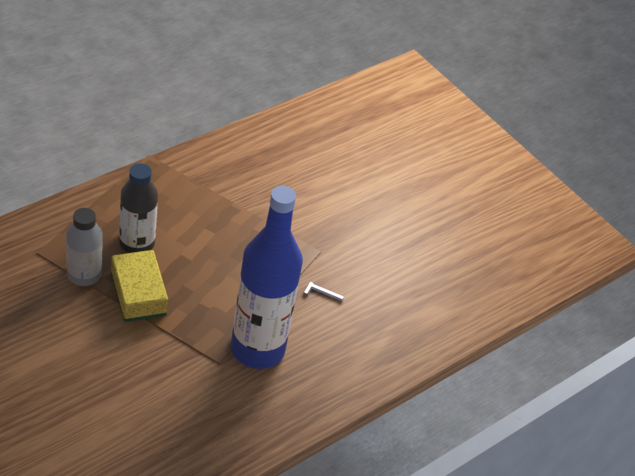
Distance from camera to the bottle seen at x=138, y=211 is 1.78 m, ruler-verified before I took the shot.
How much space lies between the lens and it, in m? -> It's 1.78 m away.
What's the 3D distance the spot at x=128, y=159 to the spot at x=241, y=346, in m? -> 1.3 m
